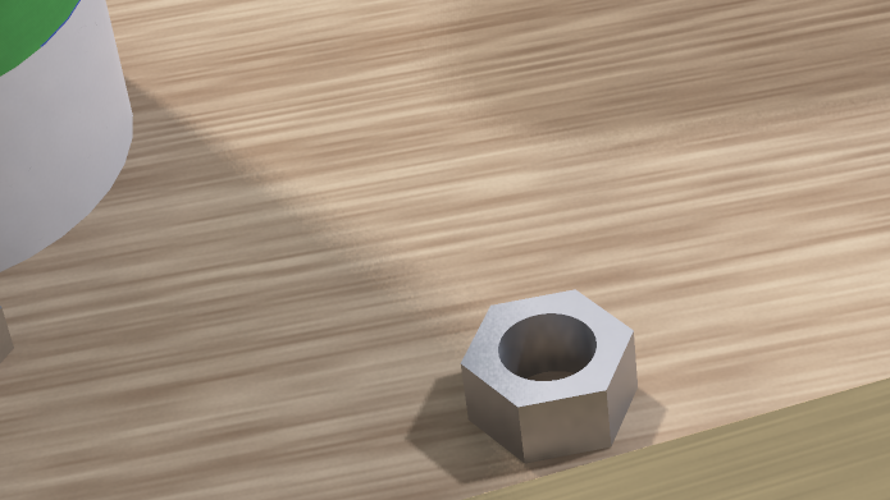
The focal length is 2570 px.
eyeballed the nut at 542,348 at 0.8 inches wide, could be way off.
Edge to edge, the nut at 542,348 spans 1.2 inches.
